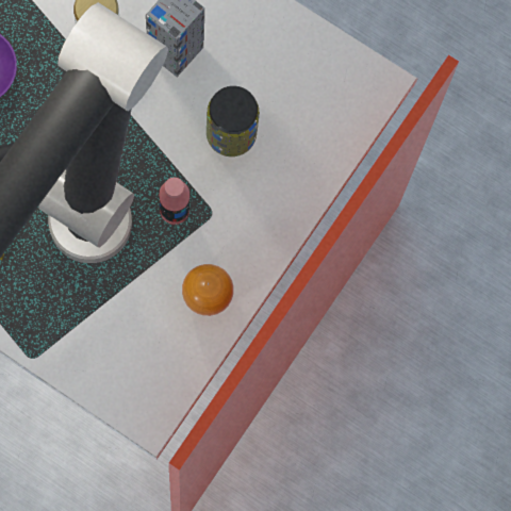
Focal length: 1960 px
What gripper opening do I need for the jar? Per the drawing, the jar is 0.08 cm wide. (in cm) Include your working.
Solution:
0.08 cm can't be right, so I'll go by the picture.
Depth ≈ 310.1 cm
Opposite edges: (207, 121), (258, 121)
Apparent size = 258 − 207 = 51 px
Physical size = depth × apparent size ÷ focal length = 310.1 × 51 ÷ 1960 = 8.1 cm
